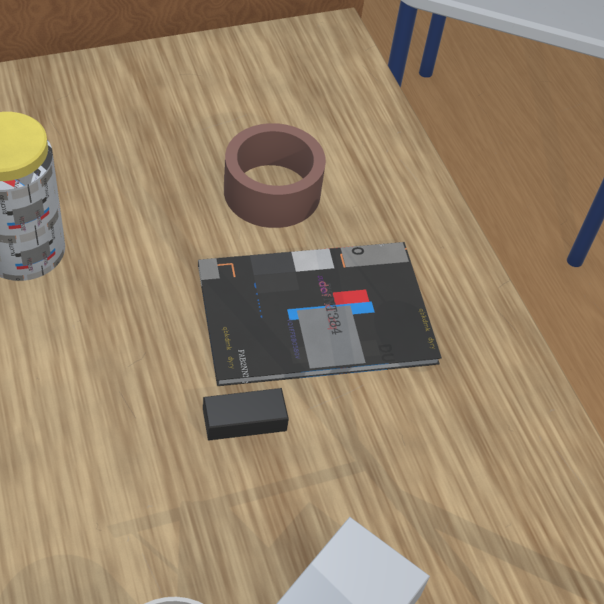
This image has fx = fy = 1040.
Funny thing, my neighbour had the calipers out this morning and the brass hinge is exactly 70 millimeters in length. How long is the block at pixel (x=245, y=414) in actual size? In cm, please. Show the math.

Distance ≈ 87.4 cm
Edge pixels: (204, 418), (285, 409)
Size in pixels = √((285 - 204)² + (418 - 409)²) = 81 px
Physical size = distance · size in pixels / focal length = 87.4 · 81 / 1040 = 6.8 cm
